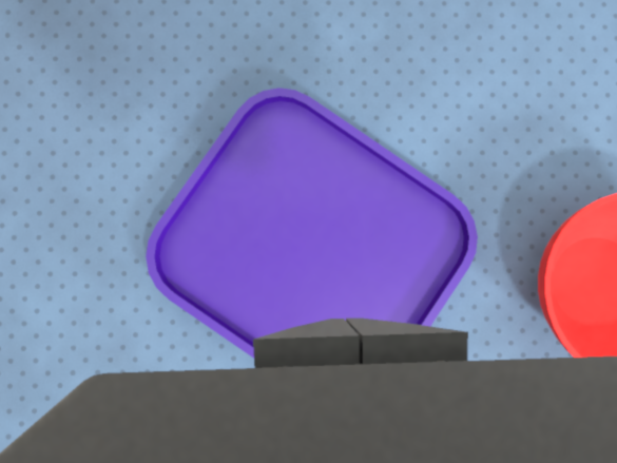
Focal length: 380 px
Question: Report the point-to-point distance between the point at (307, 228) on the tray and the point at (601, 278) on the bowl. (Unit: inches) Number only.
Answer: 7.6

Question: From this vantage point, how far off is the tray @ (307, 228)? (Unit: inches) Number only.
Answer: 9.5

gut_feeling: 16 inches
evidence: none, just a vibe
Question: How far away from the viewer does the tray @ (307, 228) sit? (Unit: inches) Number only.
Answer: 9.5

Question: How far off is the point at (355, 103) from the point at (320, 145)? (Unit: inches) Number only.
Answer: 1.5

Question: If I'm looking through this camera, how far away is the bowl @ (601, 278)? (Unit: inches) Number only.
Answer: 9.4

